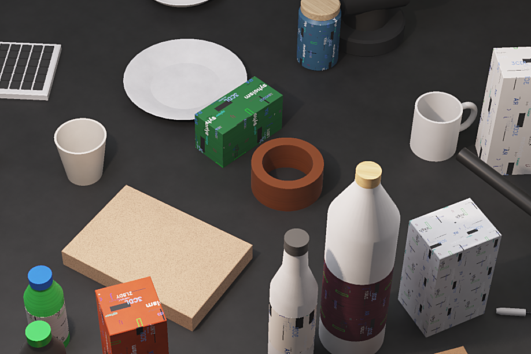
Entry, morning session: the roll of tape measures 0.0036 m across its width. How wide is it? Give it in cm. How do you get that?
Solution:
0.0036 m can't be right, so I'll go by the picture.
Distance ≈ 178.6 cm
Edge pixels: (251, 174), (323, 174)
Size in the image = 323 - 251 = 72 px
Focal length ≈ 1220 px
Actual size = distance × size in the image / focal length = 178.6 × 72 / 1220 = 10.5 cm
